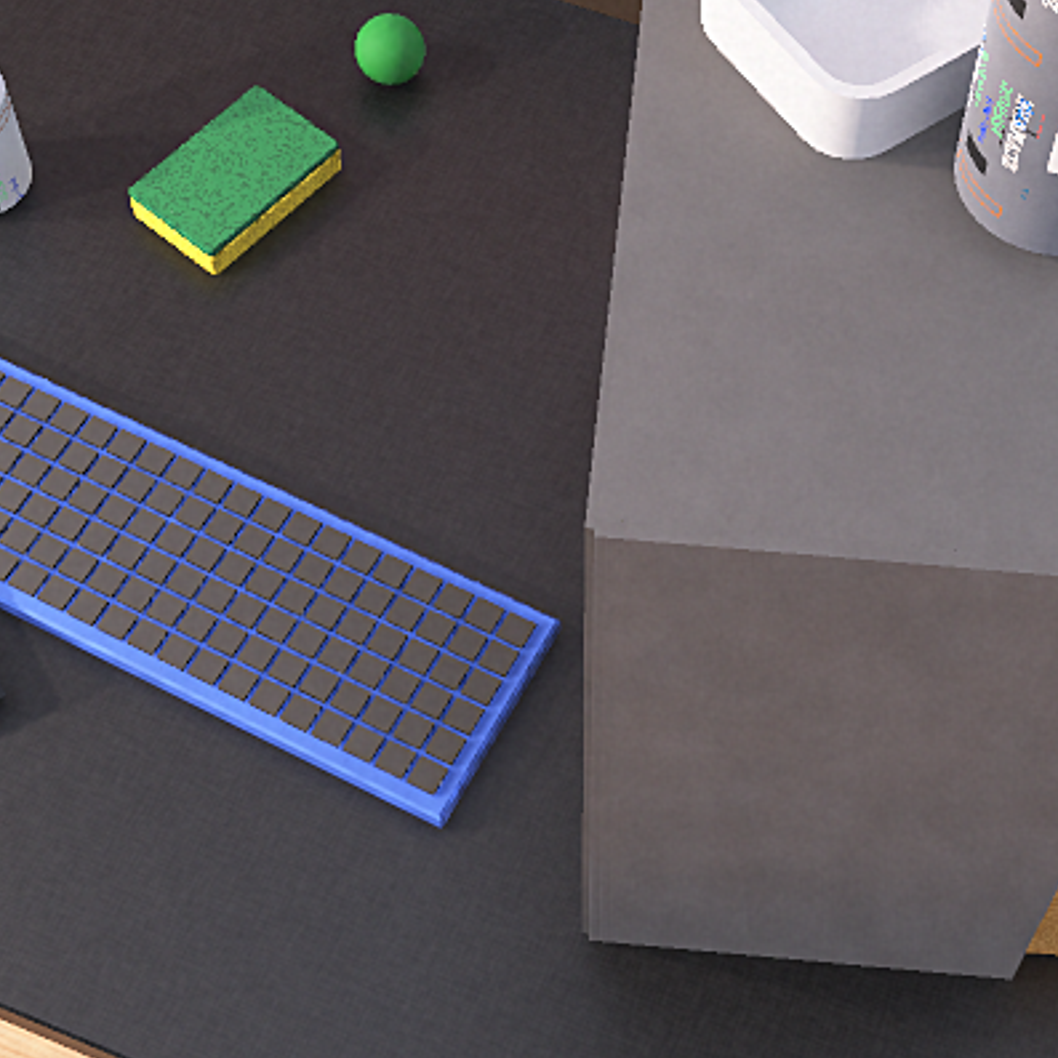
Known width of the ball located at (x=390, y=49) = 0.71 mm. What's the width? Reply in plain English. That 0.71 mm doesn't fit this picture. I'd estimate 41 mm.
